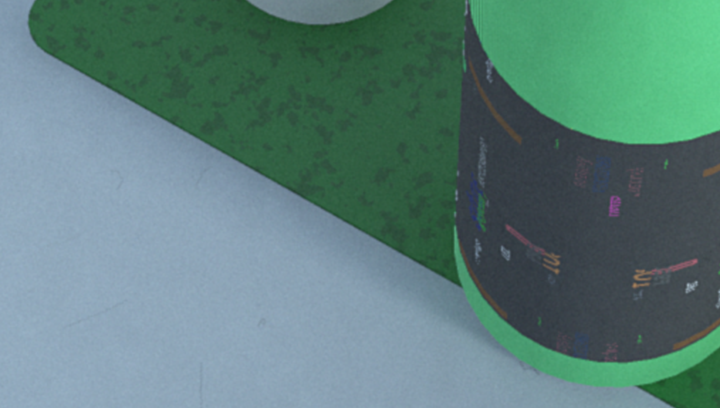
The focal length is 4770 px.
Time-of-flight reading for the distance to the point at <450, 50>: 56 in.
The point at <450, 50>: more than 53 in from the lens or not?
yes
